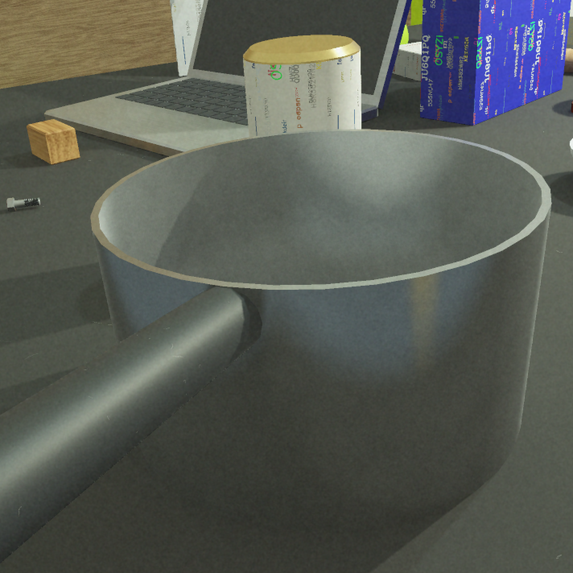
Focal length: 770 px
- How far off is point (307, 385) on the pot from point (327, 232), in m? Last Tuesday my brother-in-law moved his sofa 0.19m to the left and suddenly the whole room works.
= 0.17
